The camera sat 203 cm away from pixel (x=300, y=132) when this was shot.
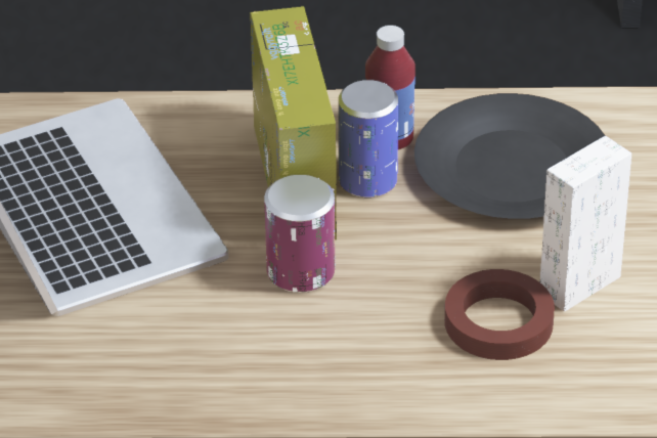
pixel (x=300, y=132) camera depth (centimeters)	203
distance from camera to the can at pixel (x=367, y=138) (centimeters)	211
